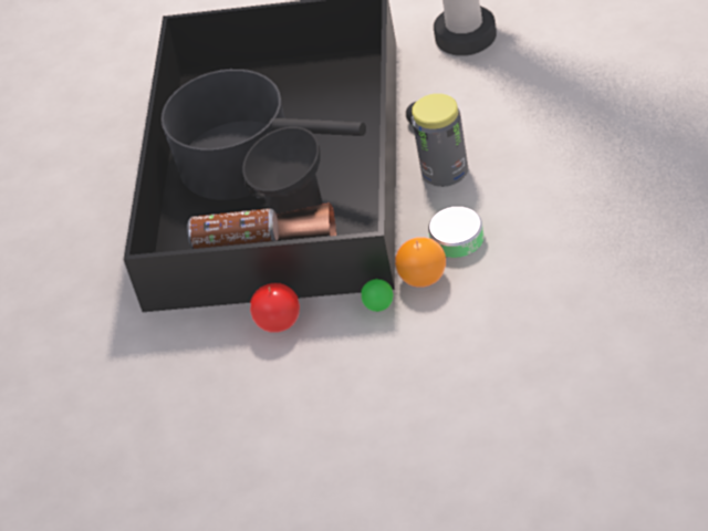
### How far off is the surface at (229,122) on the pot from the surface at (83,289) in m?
0.42 meters

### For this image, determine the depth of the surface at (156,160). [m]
2.83 meters

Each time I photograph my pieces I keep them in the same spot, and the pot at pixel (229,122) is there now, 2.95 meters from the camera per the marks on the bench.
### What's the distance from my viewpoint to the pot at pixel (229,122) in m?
2.95 meters

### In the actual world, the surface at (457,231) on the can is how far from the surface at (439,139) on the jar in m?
0.15 meters

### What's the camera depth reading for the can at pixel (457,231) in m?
2.64 meters

